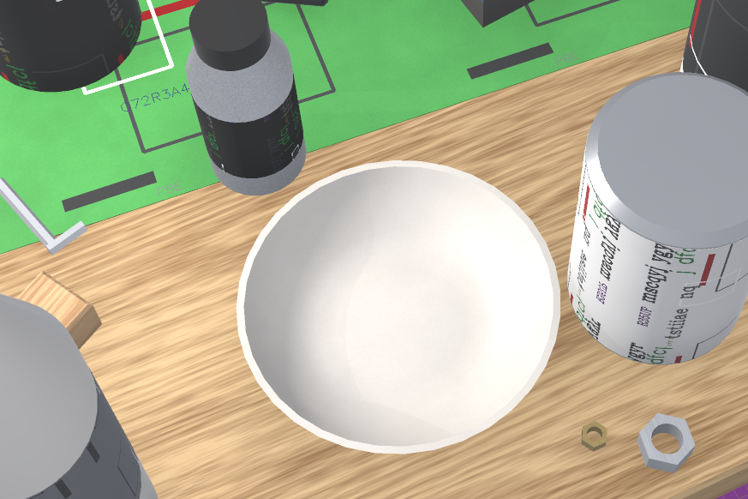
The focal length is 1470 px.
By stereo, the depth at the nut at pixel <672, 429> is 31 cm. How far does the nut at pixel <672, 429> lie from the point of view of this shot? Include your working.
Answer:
Distance = 31.0 cm (given)
Answer: 31.0 cm
